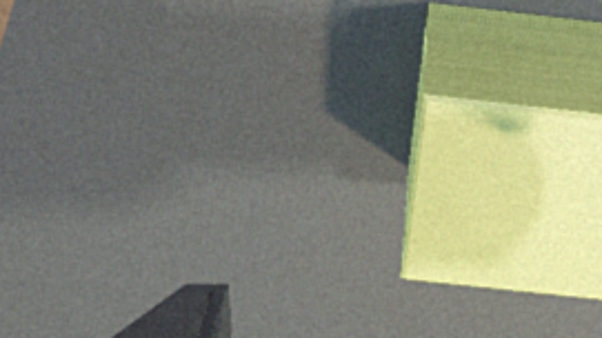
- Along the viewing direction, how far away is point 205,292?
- about 195 mm
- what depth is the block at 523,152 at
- about 230 mm
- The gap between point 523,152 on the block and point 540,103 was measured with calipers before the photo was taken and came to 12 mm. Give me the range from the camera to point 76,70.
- about 300 mm
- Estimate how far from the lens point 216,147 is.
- about 308 mm
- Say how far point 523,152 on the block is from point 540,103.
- 12 mm
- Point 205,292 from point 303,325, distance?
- about 145 mm
